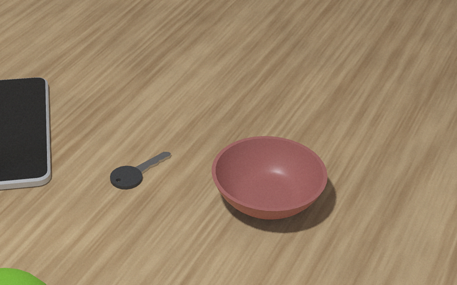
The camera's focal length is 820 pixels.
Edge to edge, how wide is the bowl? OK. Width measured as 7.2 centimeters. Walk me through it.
Actual size ~ 7.2 cm (your figure)
Answer: 7.2 cm
